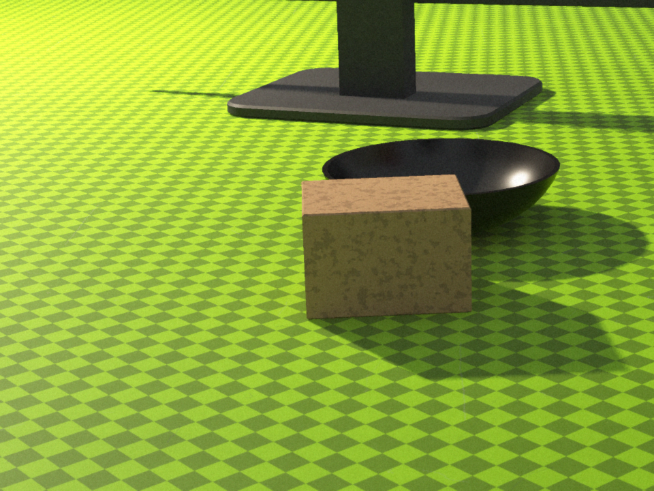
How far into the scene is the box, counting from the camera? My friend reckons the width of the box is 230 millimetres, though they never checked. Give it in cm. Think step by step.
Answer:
Actual size ≈ 7.6 cm
Opposite edges: (303, 250), (470, 243)
Size in pixels = √((470 − 303)² + (250 − 243)²) = 167 px
Focal length ≈ 1390 px
Distance = focal length × actual size / size in pixels = 1390 × 7.6 / 167 = 63.3 cm
